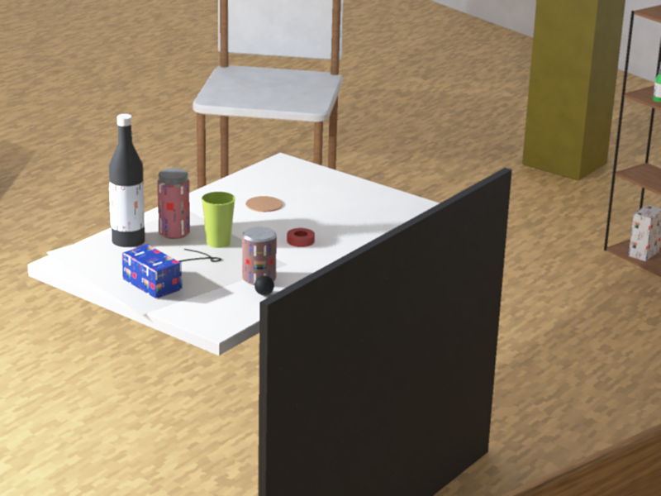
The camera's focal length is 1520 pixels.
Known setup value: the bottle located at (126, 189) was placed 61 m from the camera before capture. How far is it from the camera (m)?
Roughly 3.37 m. The 61 m figure must have the wrong number or unit.

